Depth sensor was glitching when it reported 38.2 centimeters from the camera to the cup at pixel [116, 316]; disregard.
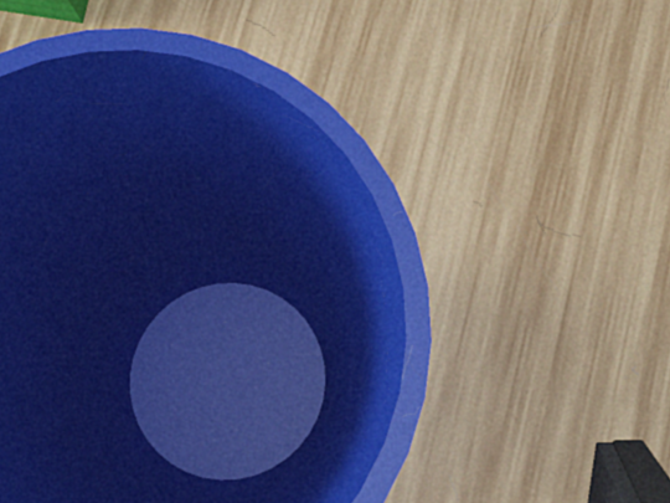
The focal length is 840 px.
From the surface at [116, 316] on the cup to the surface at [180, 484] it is 4 centimeters.
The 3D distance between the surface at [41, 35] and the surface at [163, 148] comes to 11.4 centimeters.
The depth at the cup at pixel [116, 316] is 18.7 centimeters.
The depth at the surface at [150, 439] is 20.1 centimeters.
